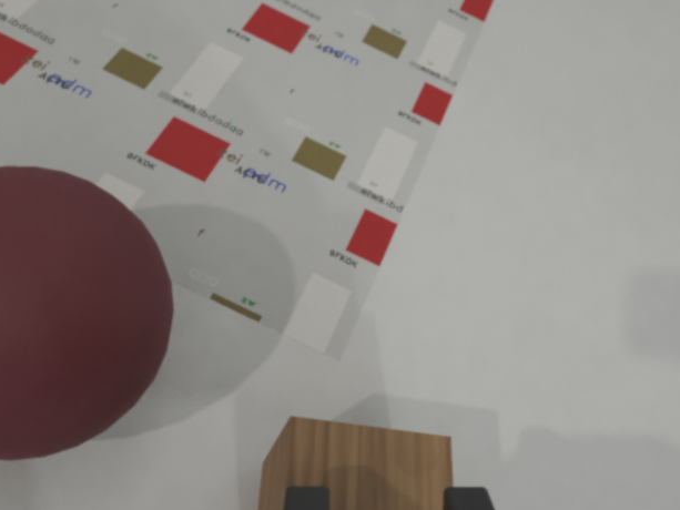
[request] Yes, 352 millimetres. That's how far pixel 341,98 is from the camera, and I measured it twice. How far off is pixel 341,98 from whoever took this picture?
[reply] 352 millimetres
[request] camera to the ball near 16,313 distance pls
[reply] roughly 171 millimetres
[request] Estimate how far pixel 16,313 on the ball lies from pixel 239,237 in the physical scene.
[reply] roughly 130 millimetres
